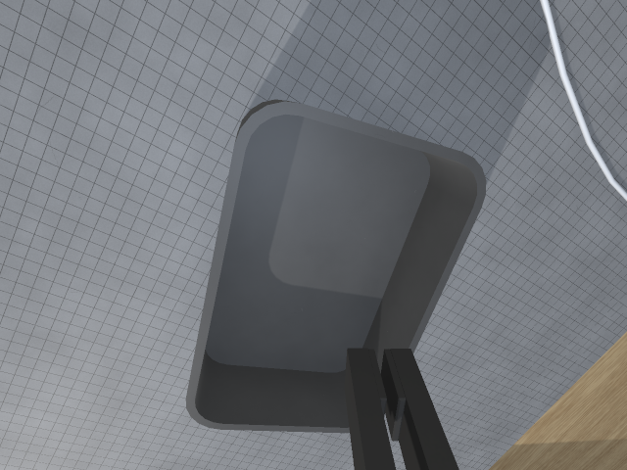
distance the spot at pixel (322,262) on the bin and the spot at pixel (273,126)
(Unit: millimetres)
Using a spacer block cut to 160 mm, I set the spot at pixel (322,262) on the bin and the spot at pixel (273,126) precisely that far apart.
160 mm.

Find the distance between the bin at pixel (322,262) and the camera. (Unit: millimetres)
388 mm.

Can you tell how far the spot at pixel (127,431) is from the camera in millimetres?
438 mm.

